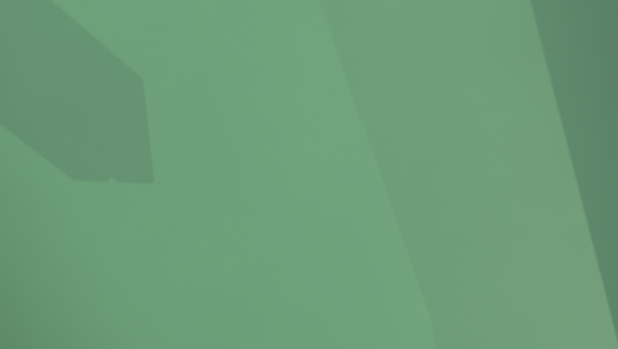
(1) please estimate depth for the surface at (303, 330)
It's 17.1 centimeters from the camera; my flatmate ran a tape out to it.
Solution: 17.1 centimeters
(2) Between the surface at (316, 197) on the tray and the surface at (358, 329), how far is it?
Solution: about 3.1 centimeters
